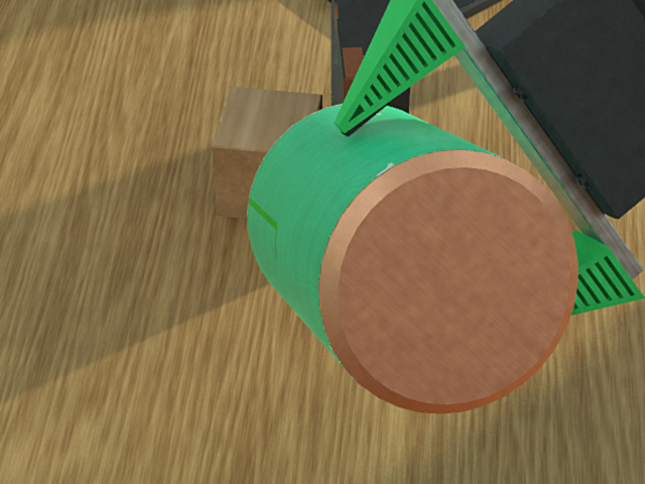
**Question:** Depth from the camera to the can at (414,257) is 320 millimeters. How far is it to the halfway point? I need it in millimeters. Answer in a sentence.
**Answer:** That comes to 160 millimeters.

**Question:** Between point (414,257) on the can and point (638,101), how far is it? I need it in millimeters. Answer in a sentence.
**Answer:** A straight line from point (414,257) on the can to point (638,101) would be 71 millimeters long.

